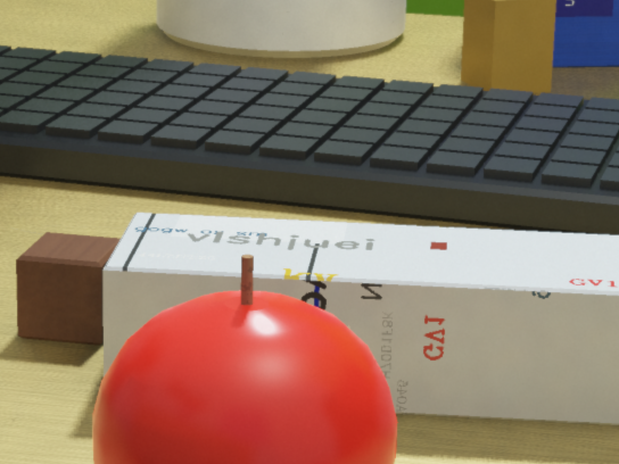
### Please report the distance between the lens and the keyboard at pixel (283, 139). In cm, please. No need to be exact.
Around 72 cm

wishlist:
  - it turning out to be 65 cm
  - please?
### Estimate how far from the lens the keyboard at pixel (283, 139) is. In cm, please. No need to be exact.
Around 72 cm

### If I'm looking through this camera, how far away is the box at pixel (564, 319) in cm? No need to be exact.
Around 52 cm

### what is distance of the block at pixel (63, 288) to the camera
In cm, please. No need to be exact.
Around 57 cm

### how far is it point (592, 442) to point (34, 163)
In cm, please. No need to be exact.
Around 27 cm

